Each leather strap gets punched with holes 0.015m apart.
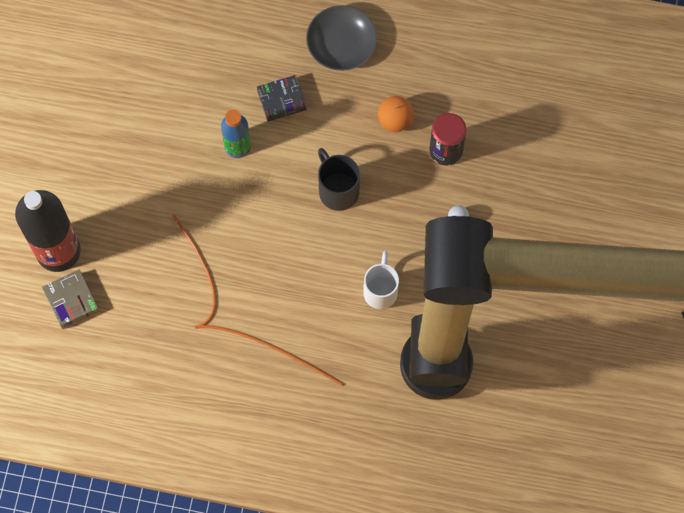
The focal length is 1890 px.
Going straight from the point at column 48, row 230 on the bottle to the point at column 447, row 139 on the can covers 0.8m.
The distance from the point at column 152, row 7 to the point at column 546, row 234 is 0.9m.
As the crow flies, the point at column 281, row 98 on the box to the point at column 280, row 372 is 0.5m.
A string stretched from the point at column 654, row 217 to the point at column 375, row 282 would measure 0.6m.
